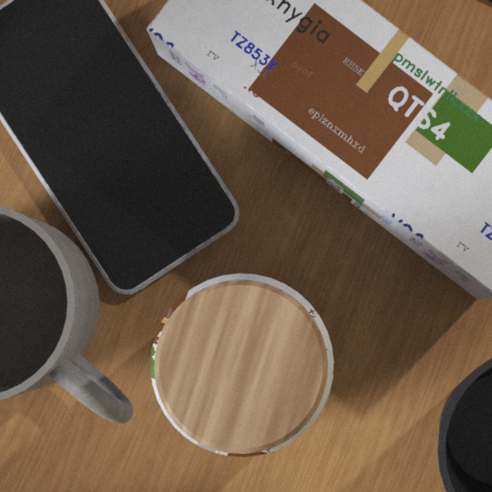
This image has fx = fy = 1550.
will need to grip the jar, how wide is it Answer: roughly 0.067 meters
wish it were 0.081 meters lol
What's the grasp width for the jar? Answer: roughly 0.067 meters
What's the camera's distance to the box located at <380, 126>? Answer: roughly 0.65 meters
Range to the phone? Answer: roughly 0.709 meters
